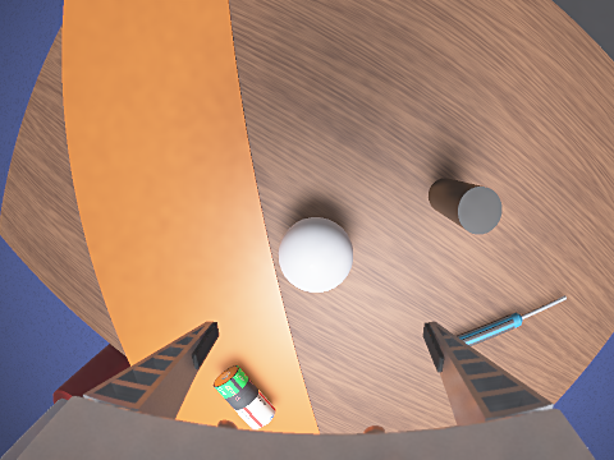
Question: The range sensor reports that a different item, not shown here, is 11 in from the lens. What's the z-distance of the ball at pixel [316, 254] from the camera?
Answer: Close to 8.9 in.

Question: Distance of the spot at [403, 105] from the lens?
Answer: Roughly 9.8 in from the viewpoint.

